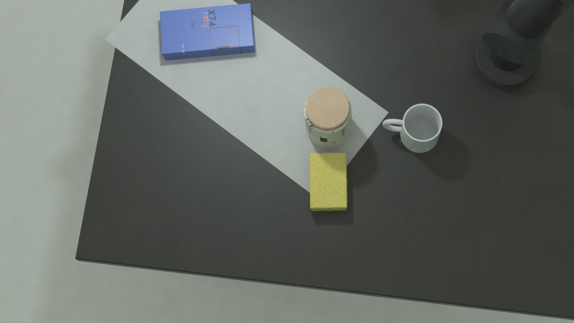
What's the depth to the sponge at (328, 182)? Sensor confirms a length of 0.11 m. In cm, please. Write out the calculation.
Real size ≈ 11.0 cm (from the question)
Edges: (328, 152), (328, 211)
Size in pixels = 211 - 152 = 59 px
Focal length ≈ 1040 px
Distance = focal length × real size / size in pixels = 1040 × 11.0 / 59 = 193.9 cm
